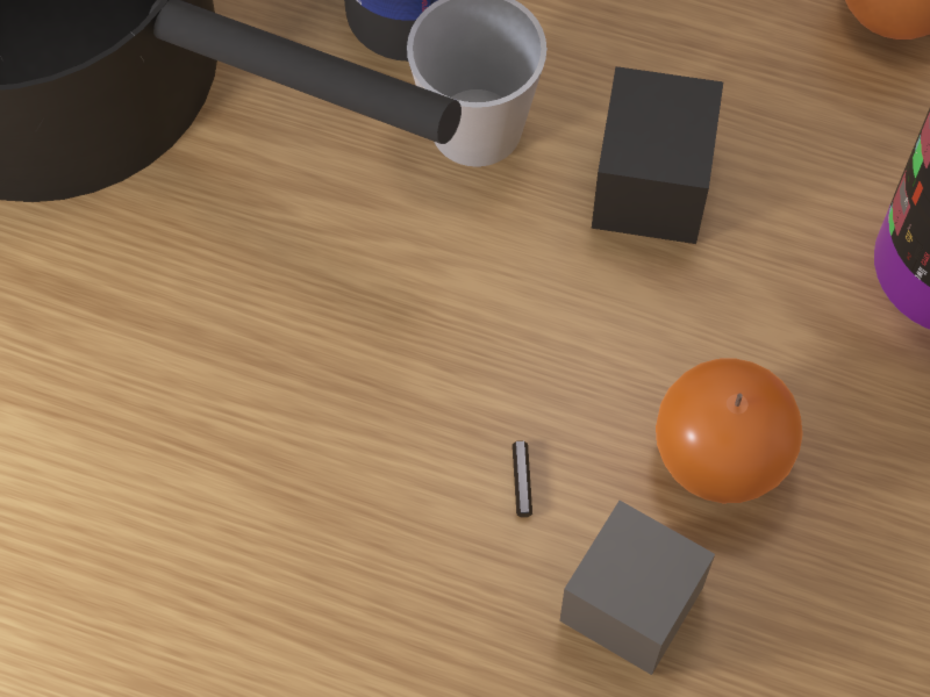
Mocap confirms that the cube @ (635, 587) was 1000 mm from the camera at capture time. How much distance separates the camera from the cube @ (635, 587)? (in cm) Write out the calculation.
Depth = 100.0 cm, as given
Answer: 100.0 cm
